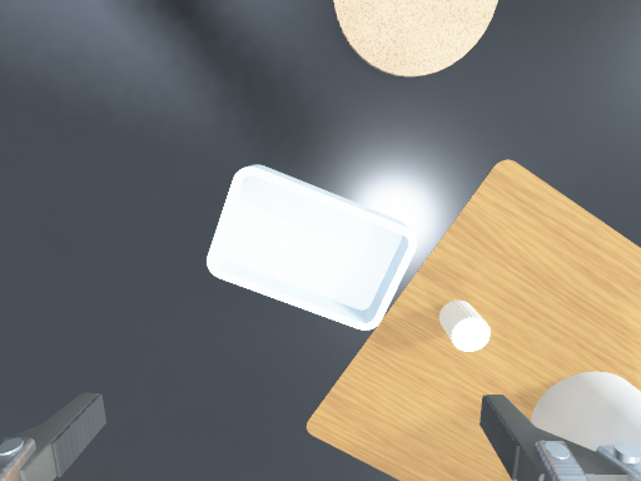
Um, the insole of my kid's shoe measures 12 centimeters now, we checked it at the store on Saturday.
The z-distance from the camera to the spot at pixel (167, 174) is 25.7 centimeters.
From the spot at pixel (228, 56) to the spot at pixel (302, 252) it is 14 centimeters.
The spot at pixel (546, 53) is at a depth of 23.5 centimeters.
